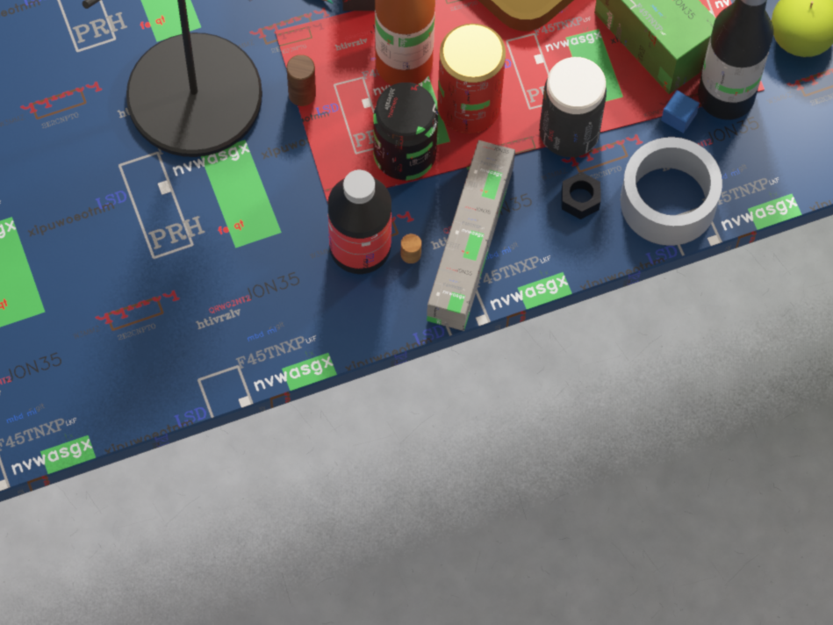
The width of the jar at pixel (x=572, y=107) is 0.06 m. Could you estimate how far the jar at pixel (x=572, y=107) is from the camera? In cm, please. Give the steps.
Actual size = 6.0 cm (from the question)
Edge pixels: (542, 102), (603, 112)
Size in the image = sqrt((603 - 542)^2 + (112 - 102)^2) = 62 px
Focal length: about 2680 px
Depth = focal length * actual size / size in the image = 2680 * 6.0 / 62 = 259.4 cm
